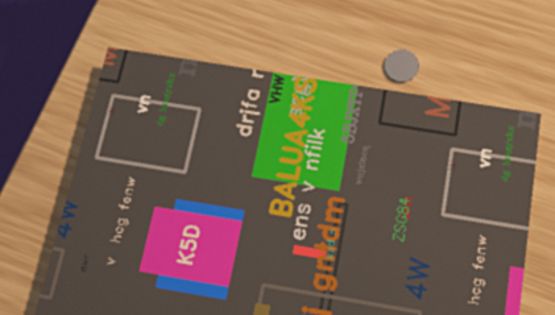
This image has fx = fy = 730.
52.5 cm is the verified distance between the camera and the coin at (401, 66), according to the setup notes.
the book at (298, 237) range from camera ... 48.7 cm
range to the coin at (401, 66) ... 52.5 cm
